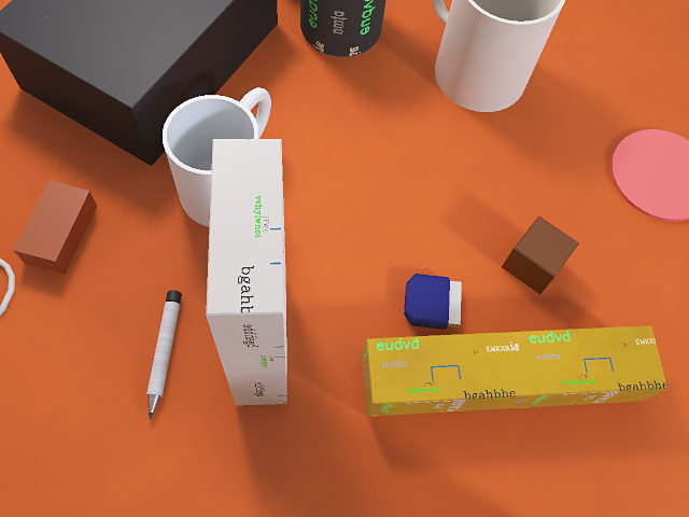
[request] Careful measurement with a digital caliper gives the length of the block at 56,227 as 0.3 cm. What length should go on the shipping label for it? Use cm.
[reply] Roughly 6.5 cm. The 0.3 cm figure must have the wrong number or unit.
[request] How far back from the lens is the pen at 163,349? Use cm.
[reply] About 50.3 cm.
